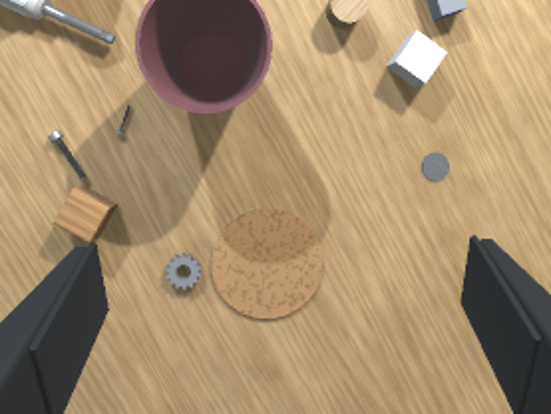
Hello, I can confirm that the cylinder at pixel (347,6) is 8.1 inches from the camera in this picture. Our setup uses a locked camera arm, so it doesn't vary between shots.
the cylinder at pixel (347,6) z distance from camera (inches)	8.1
